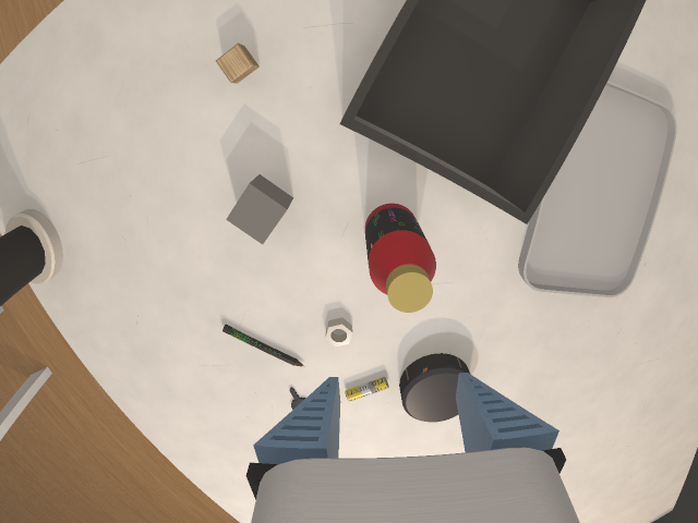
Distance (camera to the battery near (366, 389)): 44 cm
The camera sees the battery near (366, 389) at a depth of 44 cm.
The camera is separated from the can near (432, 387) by 41 cm.
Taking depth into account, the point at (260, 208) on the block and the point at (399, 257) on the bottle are 13 cm apart.
